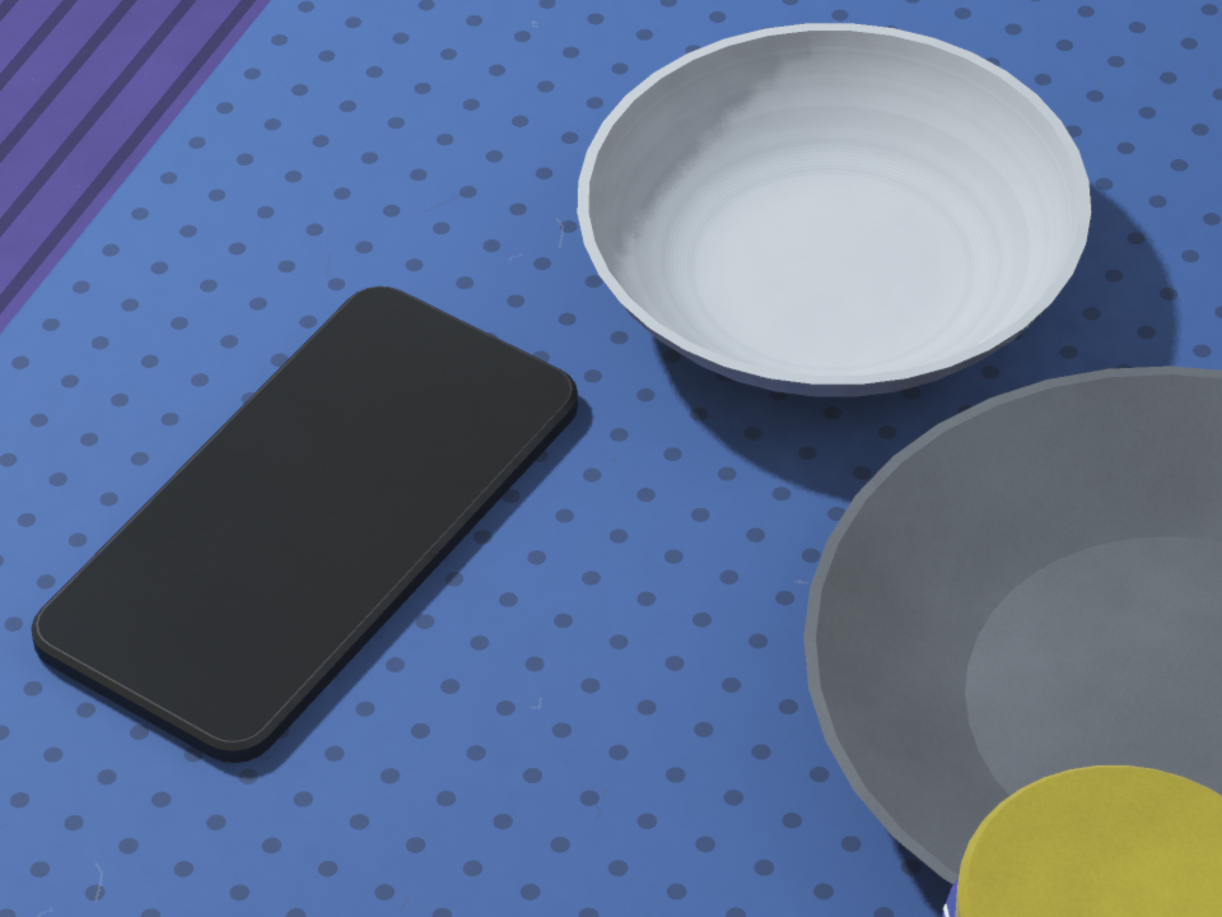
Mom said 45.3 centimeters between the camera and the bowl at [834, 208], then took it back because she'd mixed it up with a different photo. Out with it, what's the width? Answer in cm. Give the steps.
Depth ~ 113.5 cm
Edge pixels: (578, 209), (1090, 209)
Size in pixels = 1090 - 578 = 512 px
Focal length ~ 4220 px
Real size = depth * size in pixels / focal length = 113.5 * 512 / 4220 = 13.8 cm
